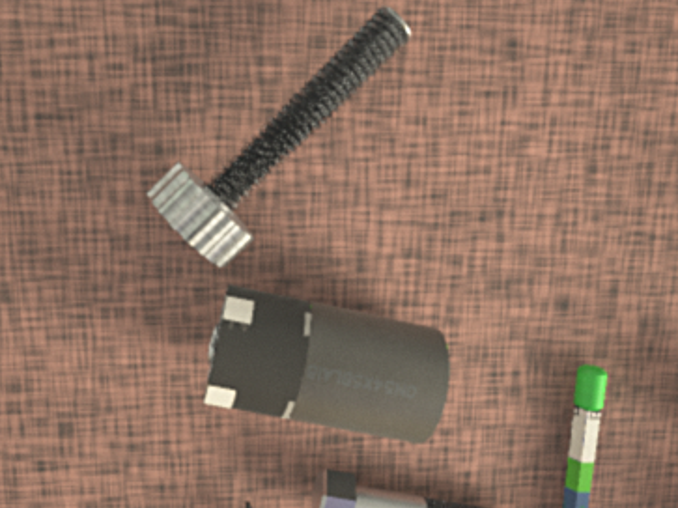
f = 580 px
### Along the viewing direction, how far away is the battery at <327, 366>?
5.8 in

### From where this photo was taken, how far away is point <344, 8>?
6.5 in

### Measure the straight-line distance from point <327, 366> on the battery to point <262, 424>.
1.8 in

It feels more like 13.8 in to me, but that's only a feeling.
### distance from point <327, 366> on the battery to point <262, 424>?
1.8 in

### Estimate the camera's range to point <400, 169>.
6.9 in

